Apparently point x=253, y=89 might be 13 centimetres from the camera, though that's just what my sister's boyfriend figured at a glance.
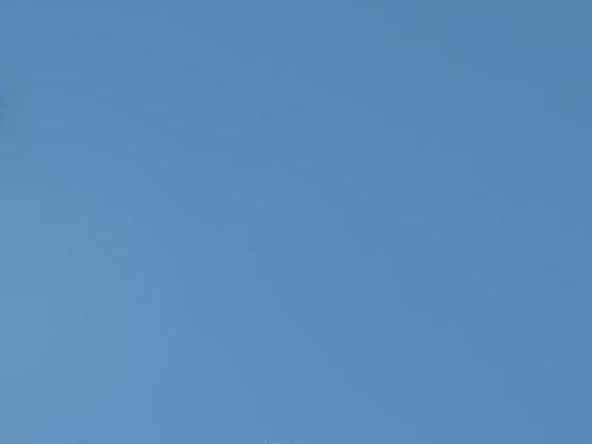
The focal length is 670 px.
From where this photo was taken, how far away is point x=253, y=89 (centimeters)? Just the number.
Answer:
16.9
